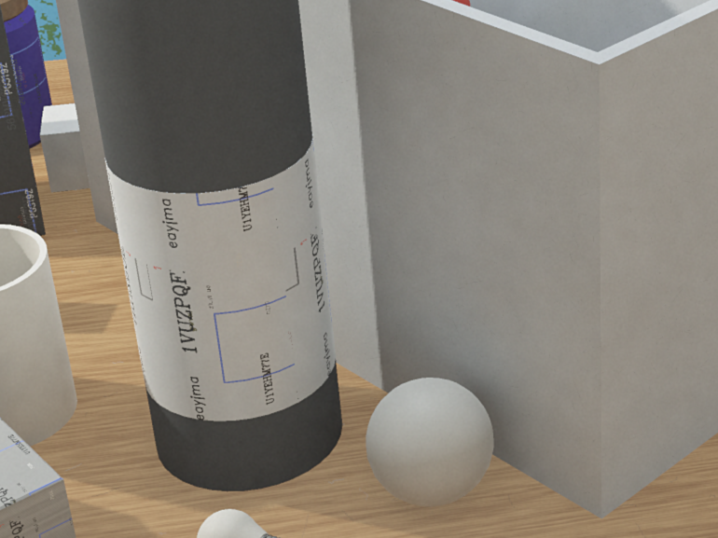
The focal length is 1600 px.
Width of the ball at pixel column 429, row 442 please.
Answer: Around 5.5 cm, I'd say.
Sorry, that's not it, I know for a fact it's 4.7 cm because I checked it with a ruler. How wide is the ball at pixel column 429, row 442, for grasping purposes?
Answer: 4.7 cm wide.
